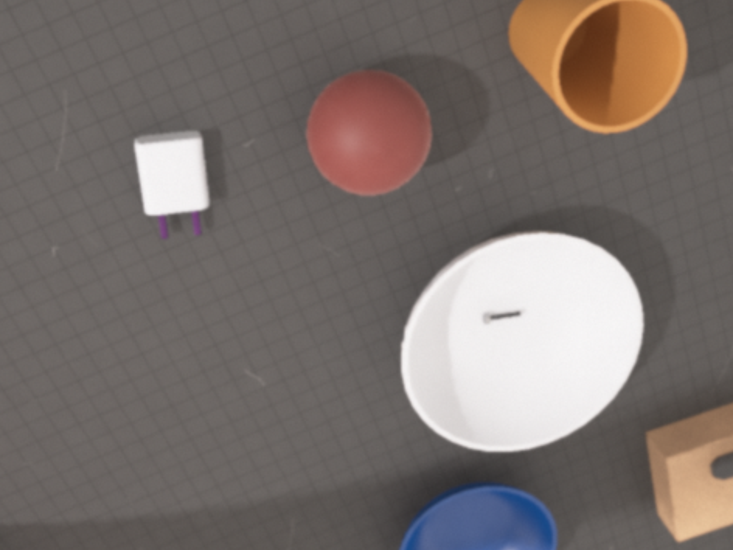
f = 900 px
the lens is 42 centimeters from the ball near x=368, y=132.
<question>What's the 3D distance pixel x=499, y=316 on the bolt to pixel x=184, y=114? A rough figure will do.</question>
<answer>22 centimeters</answer>
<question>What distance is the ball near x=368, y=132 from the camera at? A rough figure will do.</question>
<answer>42 centimeters</answer>
